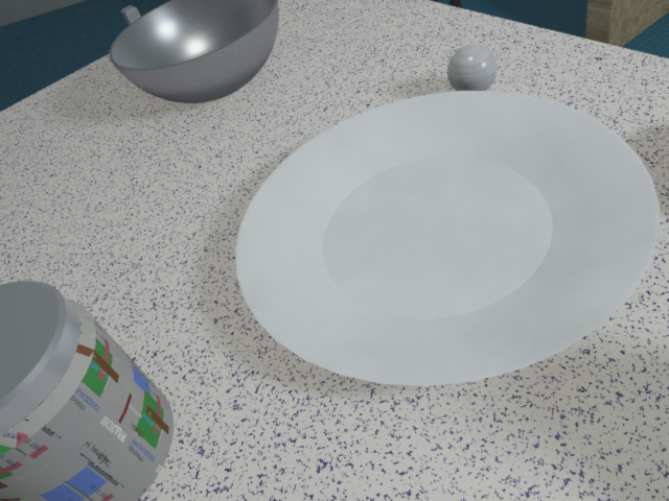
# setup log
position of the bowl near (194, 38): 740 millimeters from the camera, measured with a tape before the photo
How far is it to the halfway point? 370 millimeters.
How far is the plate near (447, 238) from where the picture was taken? 421 millimeters.
